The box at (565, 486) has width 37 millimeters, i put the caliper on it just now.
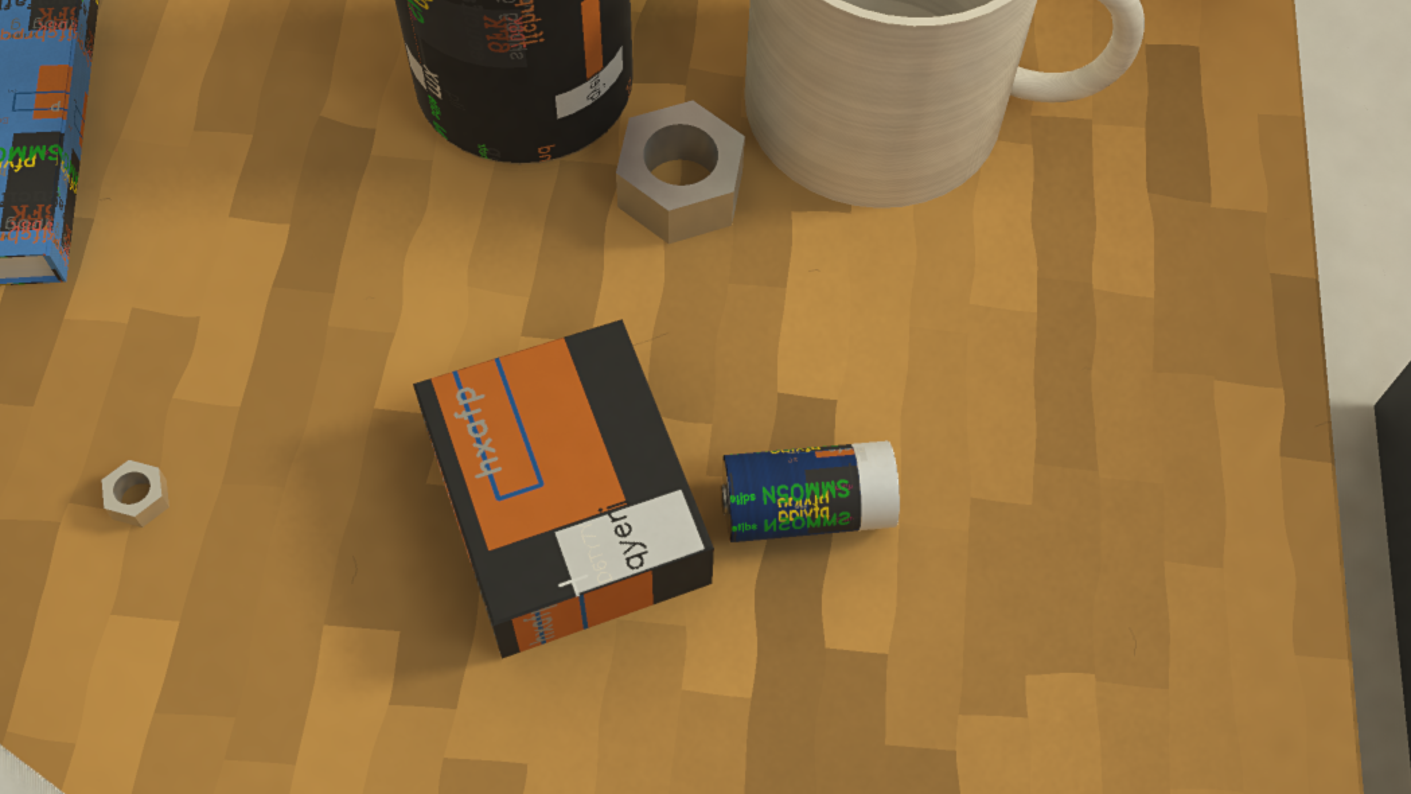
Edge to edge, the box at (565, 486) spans 37 millimeters.
